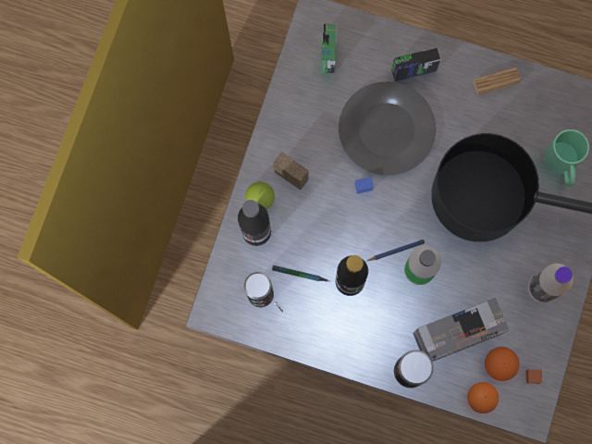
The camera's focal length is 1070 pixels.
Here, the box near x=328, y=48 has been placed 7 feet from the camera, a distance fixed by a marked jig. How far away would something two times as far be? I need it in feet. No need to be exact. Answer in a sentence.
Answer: It works out to 14 feet.
